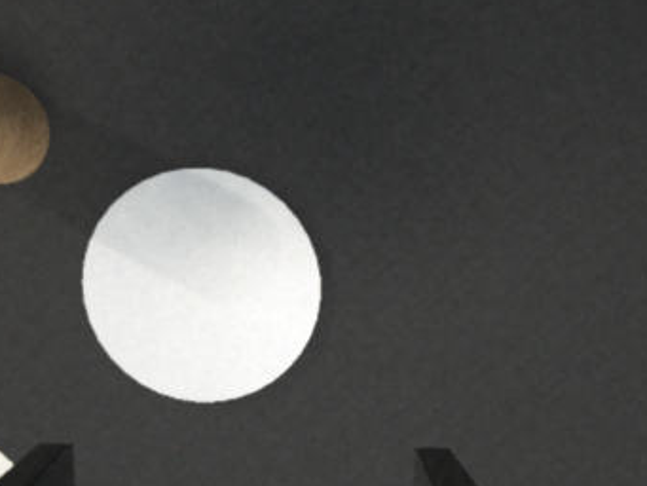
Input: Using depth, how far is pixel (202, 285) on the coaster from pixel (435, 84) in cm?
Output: 13.2
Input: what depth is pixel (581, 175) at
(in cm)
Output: 29.1
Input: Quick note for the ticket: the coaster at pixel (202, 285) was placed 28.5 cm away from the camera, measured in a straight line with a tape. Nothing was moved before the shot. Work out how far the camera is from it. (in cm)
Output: 28.5
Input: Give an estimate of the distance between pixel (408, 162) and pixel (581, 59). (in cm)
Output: 8.3
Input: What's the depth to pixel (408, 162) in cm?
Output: 28.7
